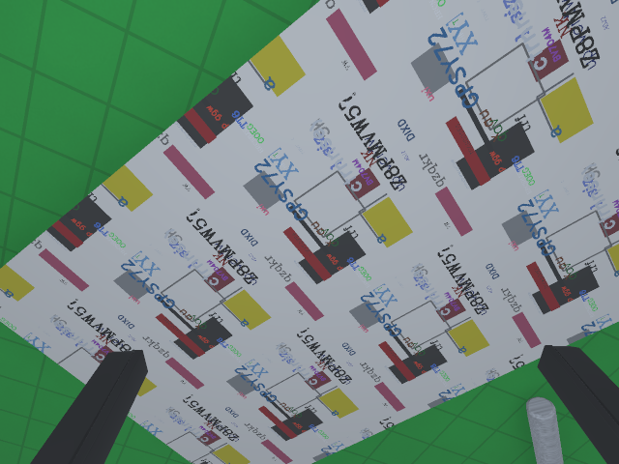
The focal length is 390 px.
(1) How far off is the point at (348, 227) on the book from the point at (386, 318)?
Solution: 4 cm
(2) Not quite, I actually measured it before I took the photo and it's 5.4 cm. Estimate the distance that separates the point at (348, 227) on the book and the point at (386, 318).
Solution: 5.4 cm
